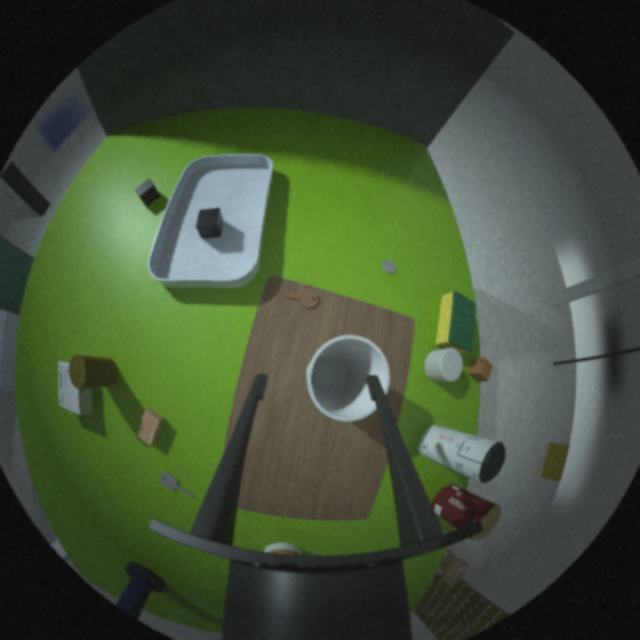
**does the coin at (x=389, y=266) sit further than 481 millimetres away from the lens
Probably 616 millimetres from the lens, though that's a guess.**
No

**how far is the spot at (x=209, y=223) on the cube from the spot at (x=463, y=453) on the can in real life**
I'd say 433 millimetres.

